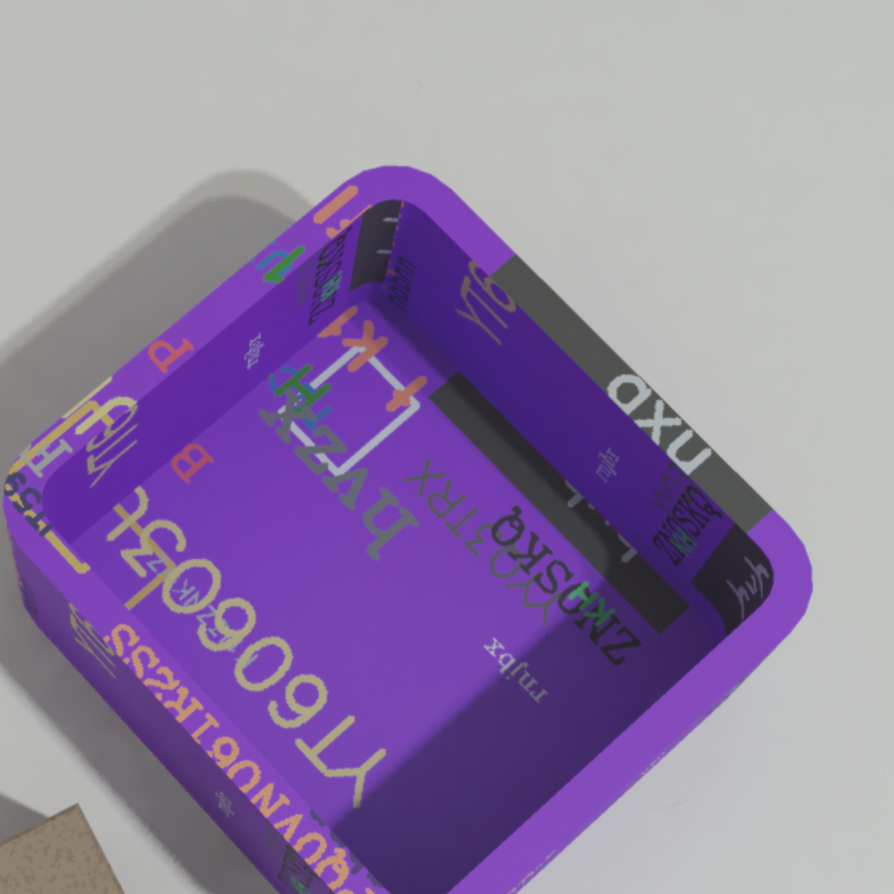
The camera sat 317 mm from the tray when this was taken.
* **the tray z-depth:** 317 mm.
